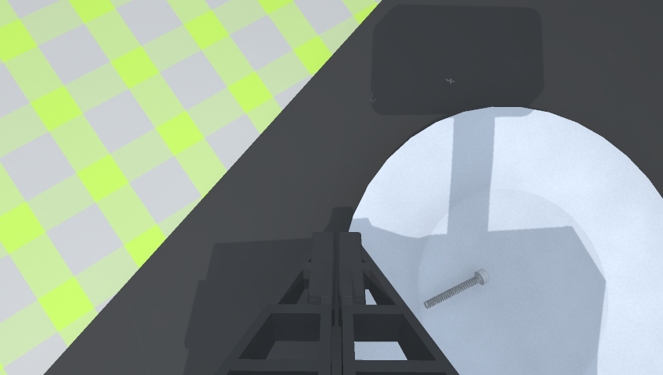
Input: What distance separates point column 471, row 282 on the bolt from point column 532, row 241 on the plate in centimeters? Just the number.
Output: 3.5
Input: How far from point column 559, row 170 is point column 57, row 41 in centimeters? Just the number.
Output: 20.9
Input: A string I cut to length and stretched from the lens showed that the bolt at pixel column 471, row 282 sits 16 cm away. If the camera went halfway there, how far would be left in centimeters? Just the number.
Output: 8
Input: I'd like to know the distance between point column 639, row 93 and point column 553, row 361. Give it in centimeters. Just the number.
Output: 13.6
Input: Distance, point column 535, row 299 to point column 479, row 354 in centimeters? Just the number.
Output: 3.3
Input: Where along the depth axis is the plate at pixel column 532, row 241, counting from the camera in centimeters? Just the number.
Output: 17.2
